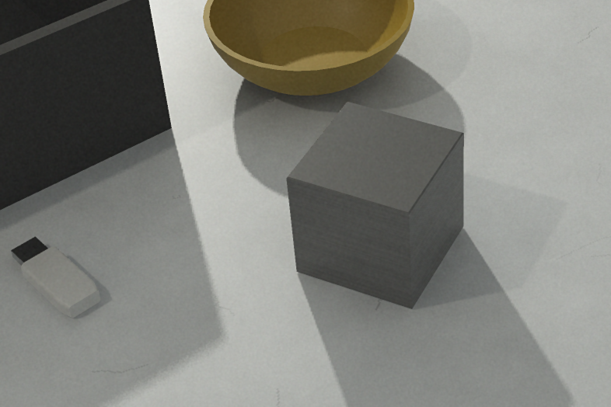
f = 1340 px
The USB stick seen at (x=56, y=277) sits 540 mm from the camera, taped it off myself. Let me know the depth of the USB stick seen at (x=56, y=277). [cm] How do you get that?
Depth ≈ 54.0 cm (given)
So the depth is 54.0 cm.
